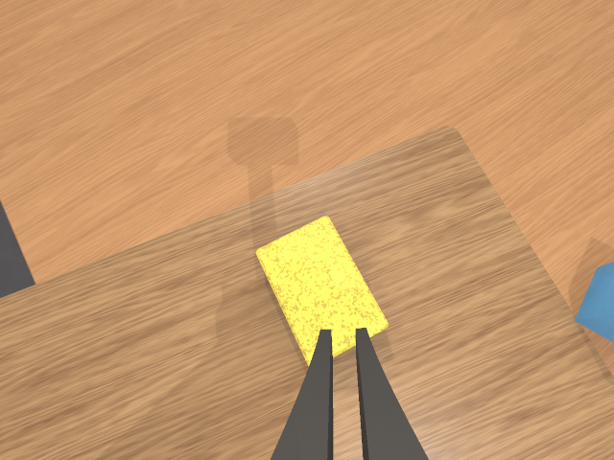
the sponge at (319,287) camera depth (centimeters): 26
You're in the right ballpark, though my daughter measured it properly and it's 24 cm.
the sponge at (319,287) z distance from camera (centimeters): 24
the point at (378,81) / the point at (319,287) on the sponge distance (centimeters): 19
